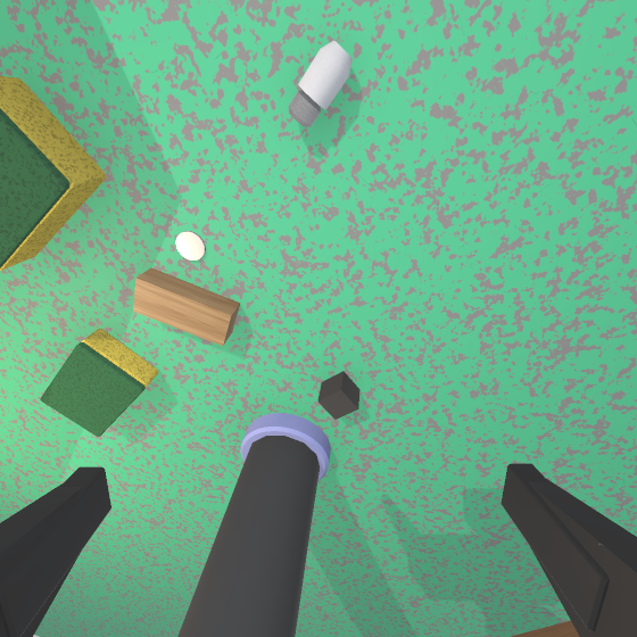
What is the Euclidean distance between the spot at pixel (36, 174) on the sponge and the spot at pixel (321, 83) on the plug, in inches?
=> 6.9 in
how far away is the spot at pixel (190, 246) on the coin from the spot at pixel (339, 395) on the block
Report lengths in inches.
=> 6.5 in
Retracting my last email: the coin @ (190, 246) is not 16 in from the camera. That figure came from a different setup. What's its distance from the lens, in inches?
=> 10.1 in
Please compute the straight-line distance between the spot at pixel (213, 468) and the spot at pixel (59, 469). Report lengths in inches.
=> 8.8 in
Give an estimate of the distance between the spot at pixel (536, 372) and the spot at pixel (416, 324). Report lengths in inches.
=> 4.1 in
